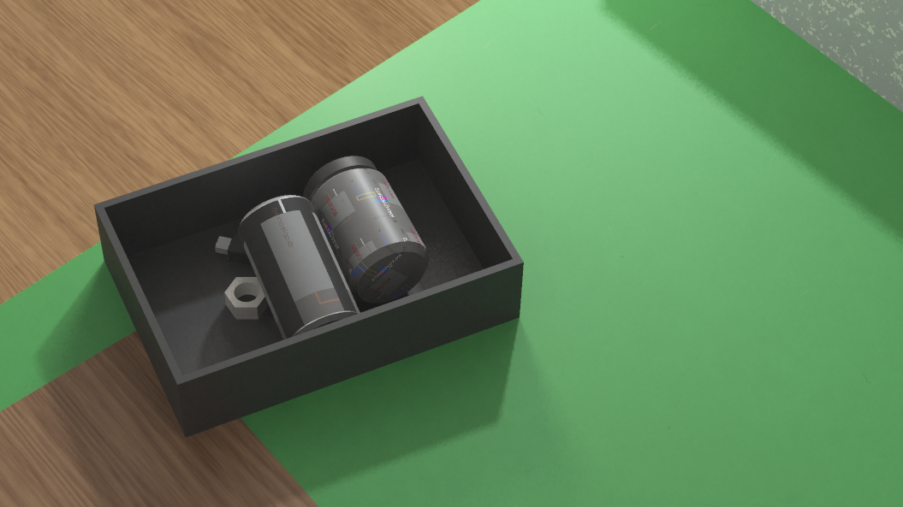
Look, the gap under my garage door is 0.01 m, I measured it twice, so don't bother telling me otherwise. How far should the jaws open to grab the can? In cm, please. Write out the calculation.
Depth ≈ 173.0 cm
Edge pixels: (259, 280), (331, 249)
Span in the image = √((331 − 259)² + (280 − 249)²) = 78 px
Focal length ≈ 2110 px
True span = depth × span in the image / focal length = 173.0 × 78 / 2110 = 6.4 cm
